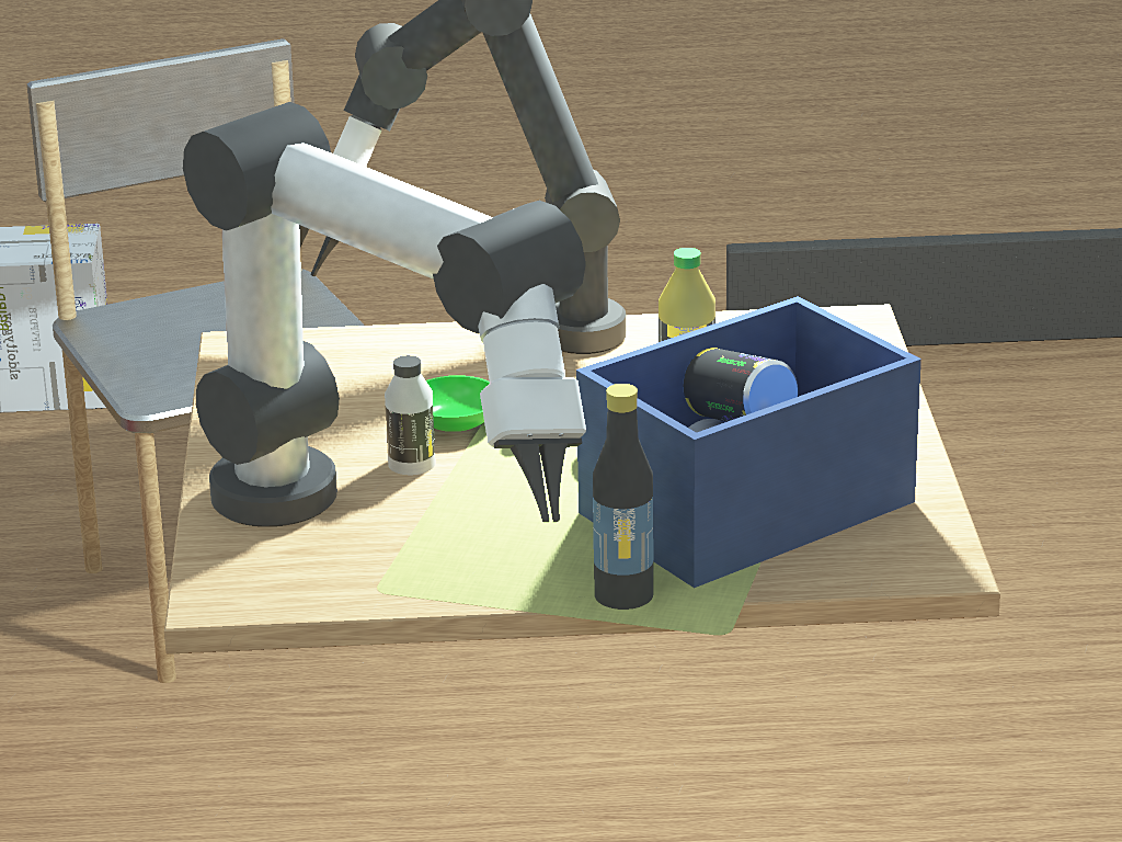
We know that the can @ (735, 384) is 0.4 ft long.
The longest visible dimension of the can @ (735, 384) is 0.4 ft.
